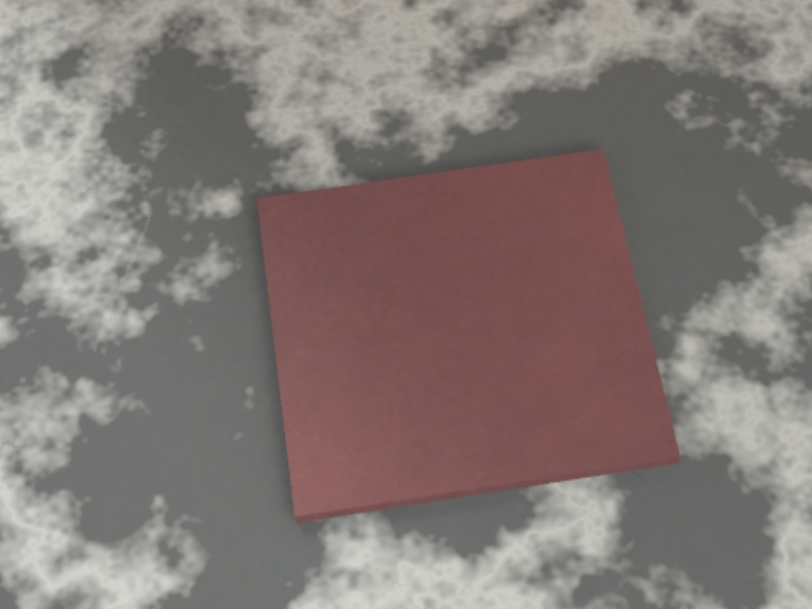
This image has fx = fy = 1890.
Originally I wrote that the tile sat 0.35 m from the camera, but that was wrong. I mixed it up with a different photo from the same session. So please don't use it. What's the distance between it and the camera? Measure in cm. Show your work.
True size ~ 7.5 cm
Edge pixels: (275, 360), (643, 308)
Apparent size = sqrt((643 - 275)**2 + (360 - 308)**2) = 372 px
Distance from the camera = focal length * true size / apparent size = 1890 * 7.5 / 372 = 38.1 cm
